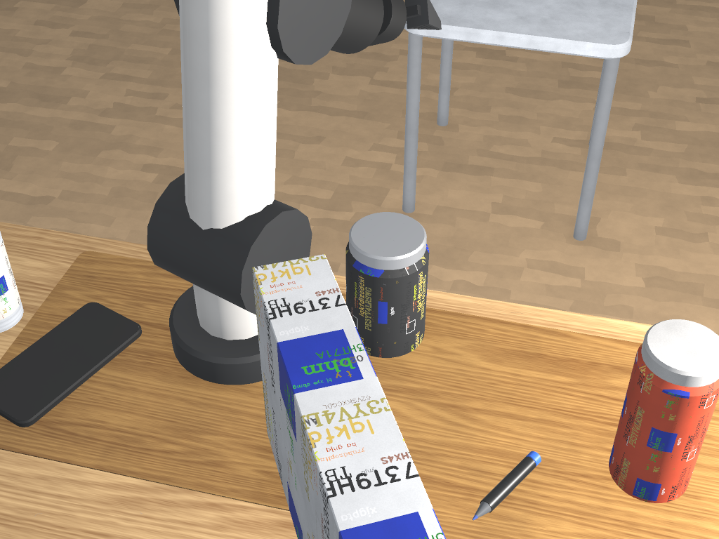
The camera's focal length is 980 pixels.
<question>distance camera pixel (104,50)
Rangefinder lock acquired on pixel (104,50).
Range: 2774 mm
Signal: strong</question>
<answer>2774 mm</answer>
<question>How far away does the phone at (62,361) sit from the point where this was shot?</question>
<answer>912 mm</answer>
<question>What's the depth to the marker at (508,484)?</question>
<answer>799 mm</answer>
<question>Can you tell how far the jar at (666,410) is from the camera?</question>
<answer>725 mm</answer>
